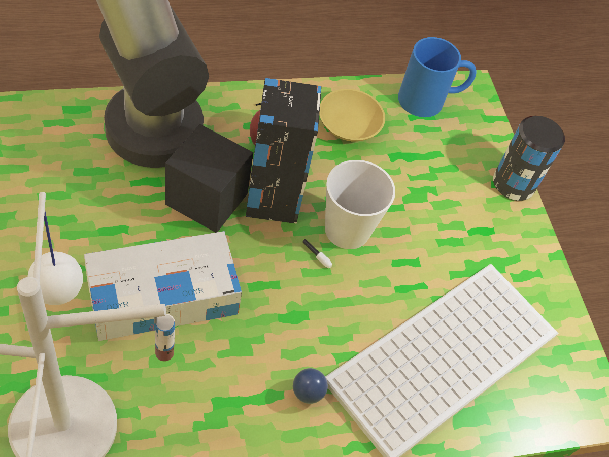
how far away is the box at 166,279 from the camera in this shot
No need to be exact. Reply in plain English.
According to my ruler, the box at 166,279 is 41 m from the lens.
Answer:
Roughly 41 in. The 41 m figure must have the wrong number or unit.
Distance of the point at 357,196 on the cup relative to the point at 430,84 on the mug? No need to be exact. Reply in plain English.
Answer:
Straight line: 9 in.
